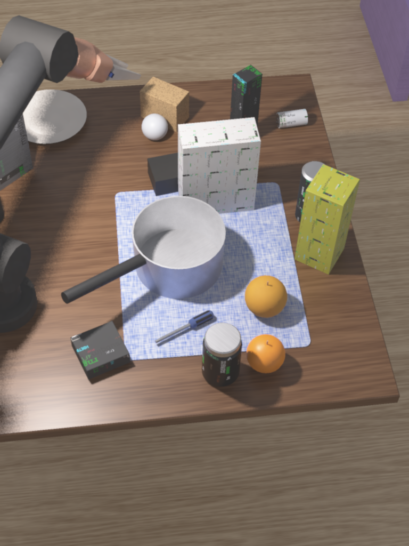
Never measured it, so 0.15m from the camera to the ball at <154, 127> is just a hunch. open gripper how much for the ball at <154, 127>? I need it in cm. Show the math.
Distance from the camera ≈ 191.5 cm
Opposite edges: (141, 126), (167, 126)
Size in pixels = 167 - 141 = 26 px
Focal length ≈ 930 px
Actual size = distance from the camera · size in pixels / focal length = 191.5 · 26 / 930 = 5.4 cm
